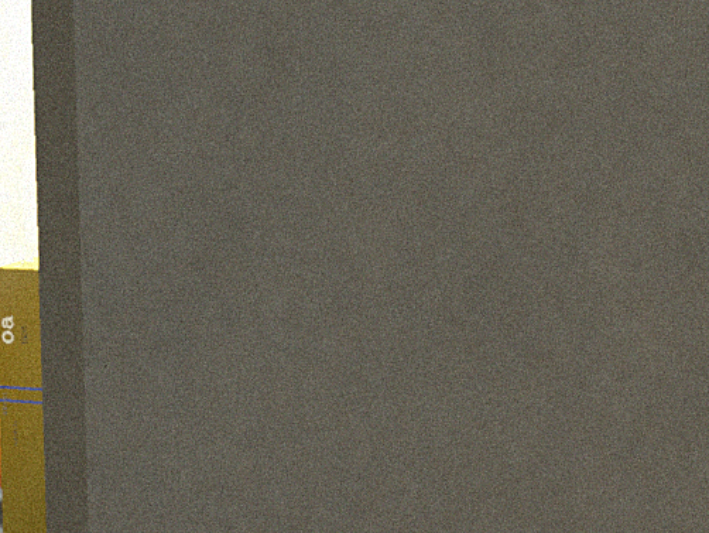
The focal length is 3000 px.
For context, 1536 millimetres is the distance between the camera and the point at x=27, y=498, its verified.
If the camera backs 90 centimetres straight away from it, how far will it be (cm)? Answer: It works out to 243.6 centimetres.
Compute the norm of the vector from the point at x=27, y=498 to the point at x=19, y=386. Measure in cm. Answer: Straight line: 5.8 centimetres.
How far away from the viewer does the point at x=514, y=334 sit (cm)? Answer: The depth is 114.9 centimetres.
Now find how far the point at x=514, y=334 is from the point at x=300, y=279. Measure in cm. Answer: I get 12.7 centimetres.
